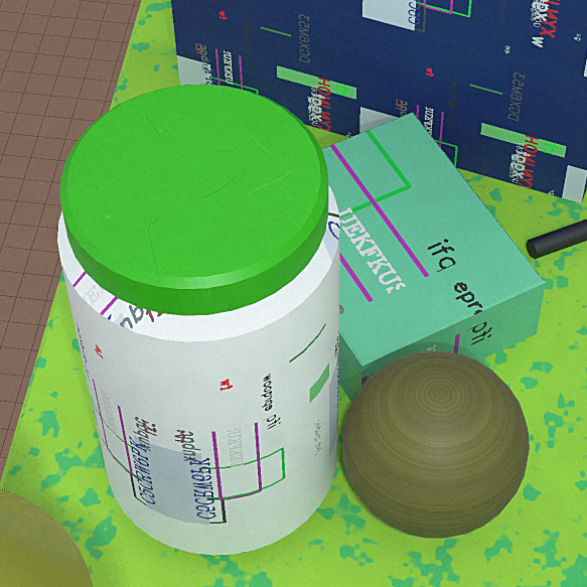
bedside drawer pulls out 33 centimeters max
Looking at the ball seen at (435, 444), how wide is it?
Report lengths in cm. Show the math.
Distance ≈ 48.4 cm
Edge pixels: (369, 378), (501, 511)
Apparent span = √((501 − 369)² + (511 − 378)²) = 187 px
Focal length ≈ 1620 px
True span = distance × apparent span / focal length = 48.4 × 187 / 1620 = 5.6 cm
